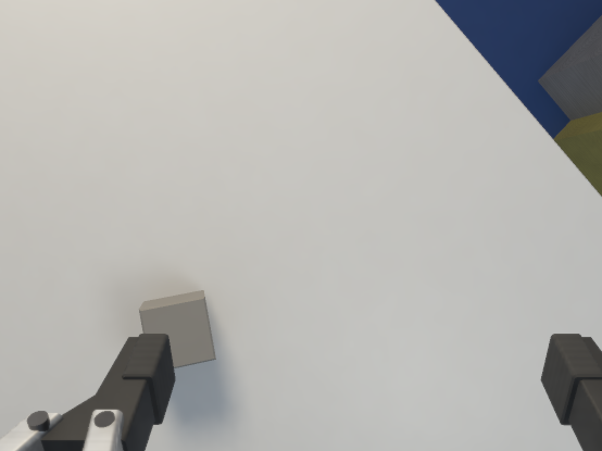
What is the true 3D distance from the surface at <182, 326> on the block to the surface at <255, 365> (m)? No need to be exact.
0.06
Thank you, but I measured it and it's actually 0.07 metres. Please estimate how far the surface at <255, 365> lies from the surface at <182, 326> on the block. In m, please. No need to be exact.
0.07
